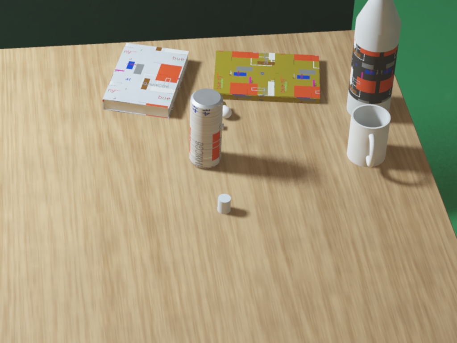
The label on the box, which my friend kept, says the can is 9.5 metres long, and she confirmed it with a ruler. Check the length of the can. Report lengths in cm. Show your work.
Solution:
9.5 metres can't be right, so I'll go by the picture.
Depth ≈ 229.5 cm
Endpoints: (205, 168), (206, 88)
Size in the image = √((206 - 205)² + (168 - 88)²) = 80 px
Focal length ≈ 1390 px
Physical size = depth · size in the image / focal length = 229.5 · 80 / 1390 = 13.2 cm
